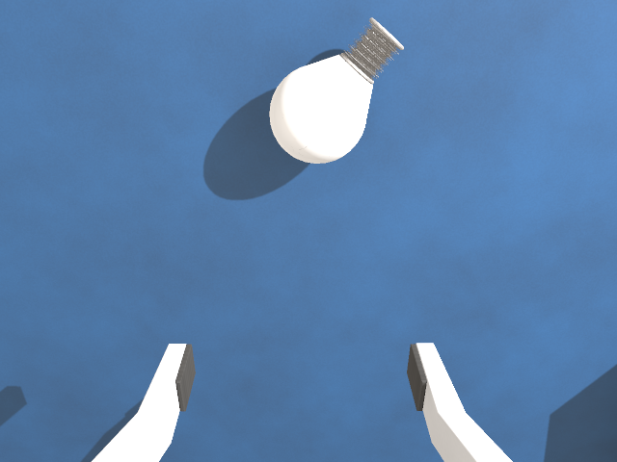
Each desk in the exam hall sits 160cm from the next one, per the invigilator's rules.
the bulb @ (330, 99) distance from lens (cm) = 17.7
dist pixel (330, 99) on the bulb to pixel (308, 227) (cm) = 7.6
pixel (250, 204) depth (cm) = 23.3
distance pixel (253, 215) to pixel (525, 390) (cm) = 18.3
